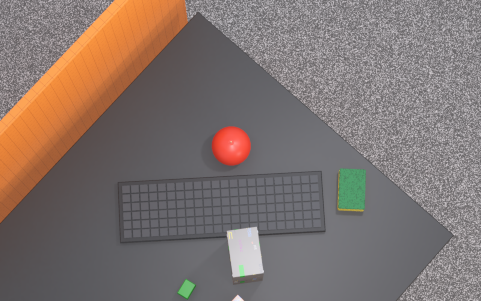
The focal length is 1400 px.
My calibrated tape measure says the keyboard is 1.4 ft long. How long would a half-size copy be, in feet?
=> 0.7 ft.
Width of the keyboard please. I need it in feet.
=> 0.4 ft.
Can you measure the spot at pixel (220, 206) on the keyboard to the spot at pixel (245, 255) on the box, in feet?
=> 0.7 ft.
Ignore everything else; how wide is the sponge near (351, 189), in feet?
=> 0.2 ft.
